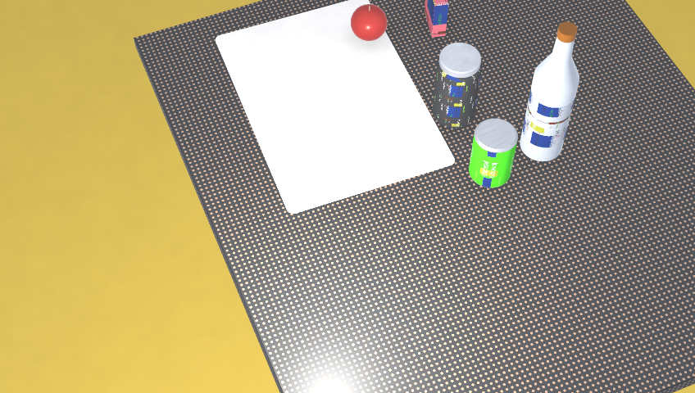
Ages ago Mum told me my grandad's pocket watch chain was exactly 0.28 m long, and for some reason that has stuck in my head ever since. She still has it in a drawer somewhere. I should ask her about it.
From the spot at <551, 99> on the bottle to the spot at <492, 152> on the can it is 0.13 m.
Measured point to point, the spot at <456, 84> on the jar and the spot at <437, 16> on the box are 0.24 m apart.
